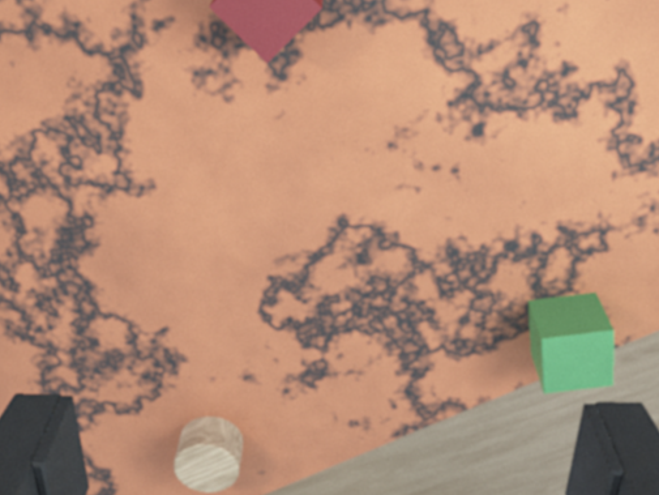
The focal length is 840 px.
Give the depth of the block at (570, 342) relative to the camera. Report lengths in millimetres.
410

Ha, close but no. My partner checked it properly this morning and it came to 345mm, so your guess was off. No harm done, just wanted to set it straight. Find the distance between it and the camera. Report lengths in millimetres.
345

